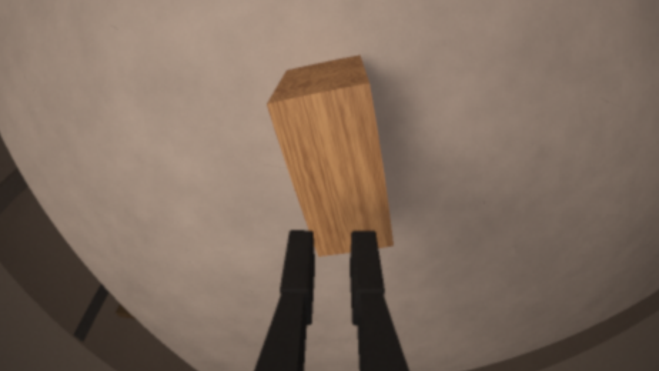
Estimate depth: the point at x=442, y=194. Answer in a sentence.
It's about 21.8 cm away.
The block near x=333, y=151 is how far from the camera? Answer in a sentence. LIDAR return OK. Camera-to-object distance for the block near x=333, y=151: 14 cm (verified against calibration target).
That's given as 14 cm.
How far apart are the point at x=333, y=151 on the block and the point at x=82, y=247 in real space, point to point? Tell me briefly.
Straight line: 34.1 cm.
